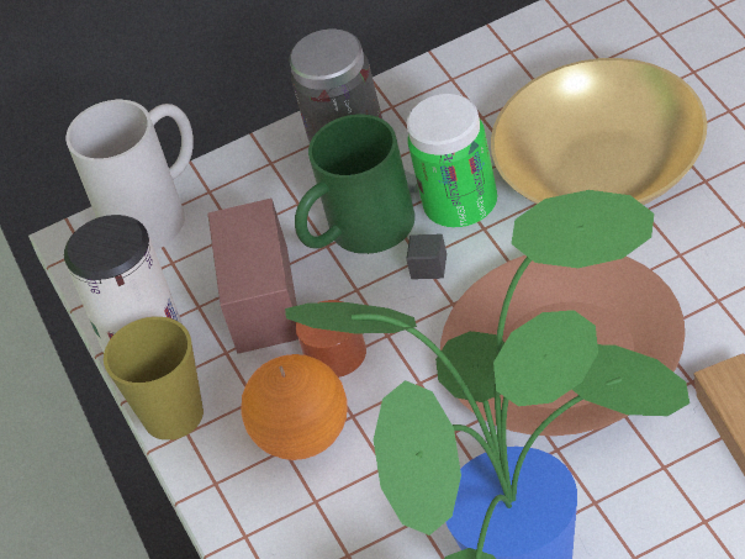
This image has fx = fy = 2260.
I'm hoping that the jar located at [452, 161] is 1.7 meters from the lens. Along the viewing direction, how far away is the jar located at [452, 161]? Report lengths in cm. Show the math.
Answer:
True size ≈ 10.8 cm
Endpoints: (436, 95), (466, 225)
Size in the image = √((466 - 436)² + (225 - 95)²) = 133 px
Depth = focal length × true size / size in the image = 2260 × 10.8 / 133 = 183.5 cm
